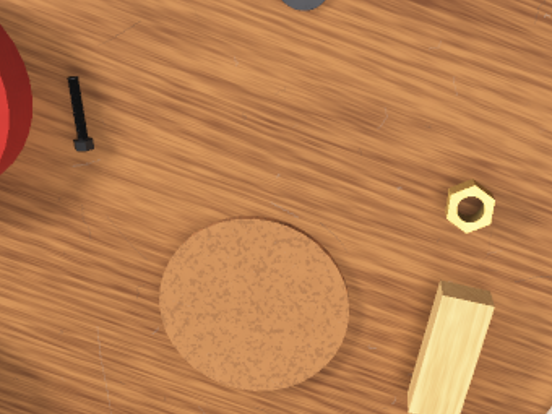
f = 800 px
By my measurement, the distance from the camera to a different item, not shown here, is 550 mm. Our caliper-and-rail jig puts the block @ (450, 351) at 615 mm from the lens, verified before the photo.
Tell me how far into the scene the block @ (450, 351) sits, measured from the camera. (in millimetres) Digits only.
615
